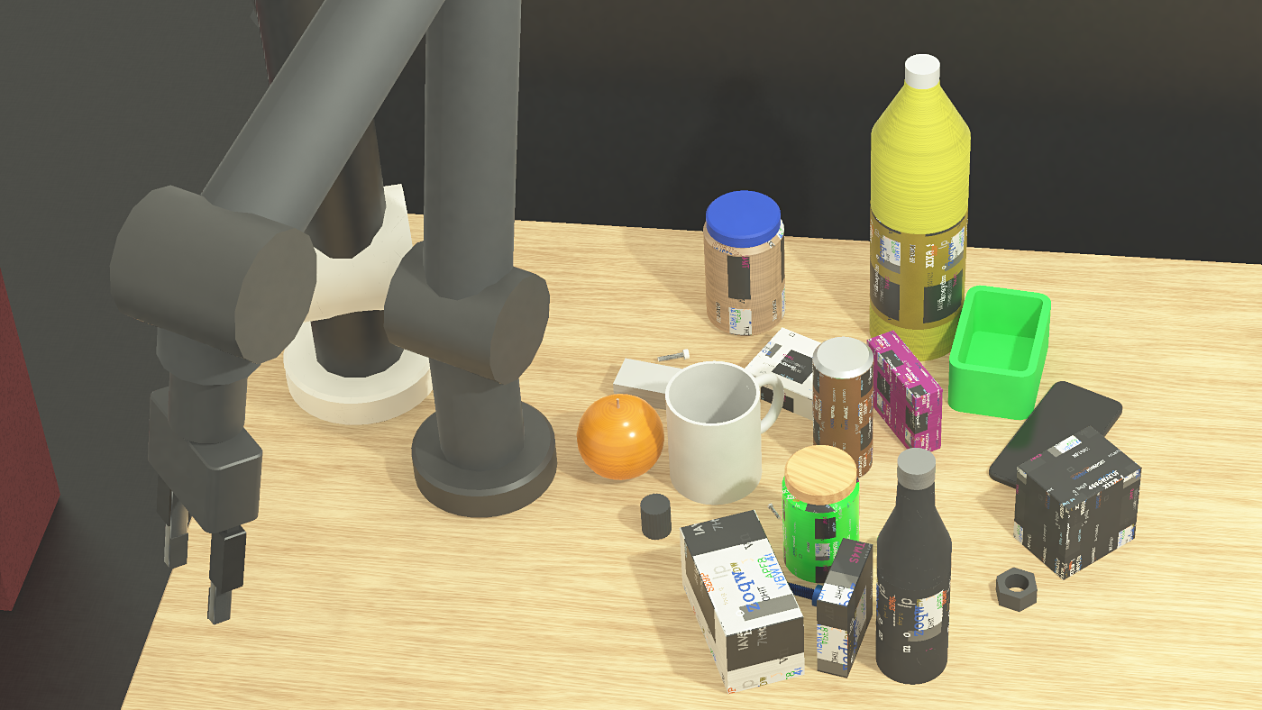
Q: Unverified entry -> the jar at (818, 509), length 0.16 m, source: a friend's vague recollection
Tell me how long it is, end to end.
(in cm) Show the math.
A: Distance from the camera ~ 240.6 cm
Endpoints: (820, 445), (820, 582)
Size in the image = 582 - 445 = 137 px
Focal length ~ 2830 px
Real size = distance from the camera * size in the image / focal length = 240.6 * 137 / 2830 = 11.6 cm
